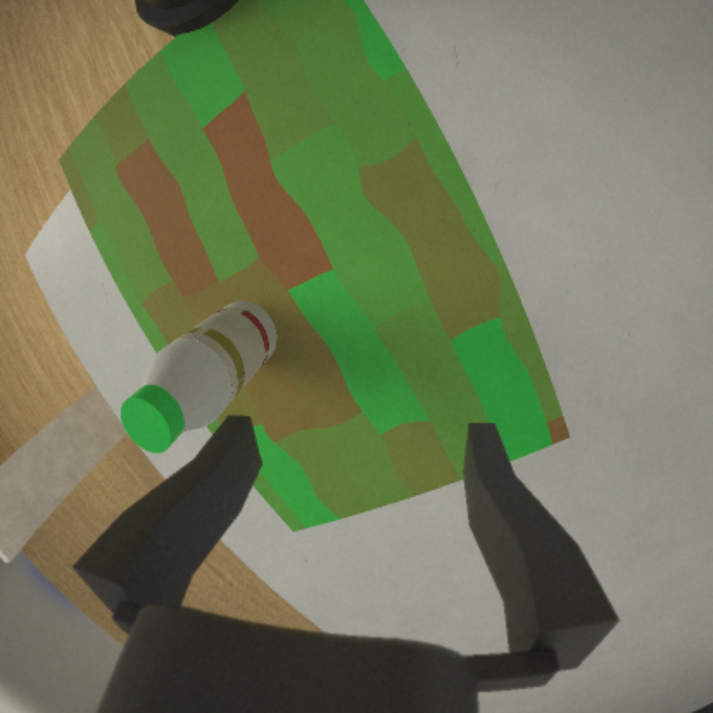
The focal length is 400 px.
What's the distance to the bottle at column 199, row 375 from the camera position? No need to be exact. ~19 cm
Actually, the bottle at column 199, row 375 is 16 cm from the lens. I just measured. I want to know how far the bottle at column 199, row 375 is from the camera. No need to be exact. 16 cm
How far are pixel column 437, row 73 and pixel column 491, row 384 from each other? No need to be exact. ~18 cm
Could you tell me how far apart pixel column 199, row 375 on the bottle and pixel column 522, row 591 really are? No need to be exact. ~14 cm
